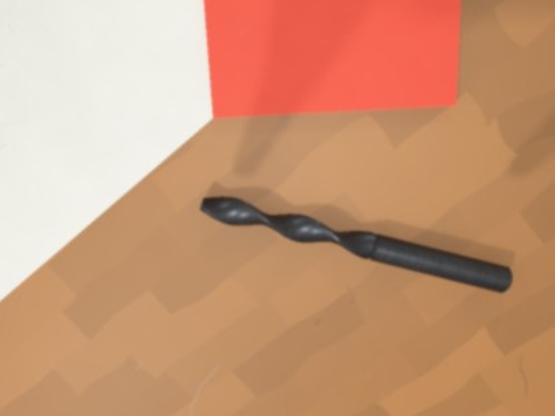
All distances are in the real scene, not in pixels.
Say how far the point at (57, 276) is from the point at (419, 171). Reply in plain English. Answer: Roughly 145 mm.
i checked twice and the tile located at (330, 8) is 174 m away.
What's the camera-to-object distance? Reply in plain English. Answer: It looks closer to 174 mm, so I'd double-check that 174 m.
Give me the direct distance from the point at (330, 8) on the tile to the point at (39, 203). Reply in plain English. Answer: 128 mm or so.
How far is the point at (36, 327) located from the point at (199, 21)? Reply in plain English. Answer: I'd say 136 mm.
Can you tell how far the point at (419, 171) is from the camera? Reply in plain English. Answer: Estimated at 190 mm.
